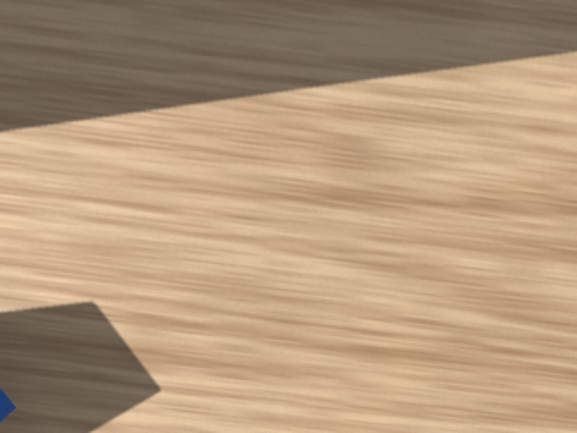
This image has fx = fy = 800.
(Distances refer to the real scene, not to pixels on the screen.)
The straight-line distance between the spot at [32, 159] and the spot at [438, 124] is 0.116 m.
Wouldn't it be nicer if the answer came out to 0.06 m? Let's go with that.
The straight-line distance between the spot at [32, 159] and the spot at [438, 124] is 0.116 m.
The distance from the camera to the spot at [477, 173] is 0.225 m.
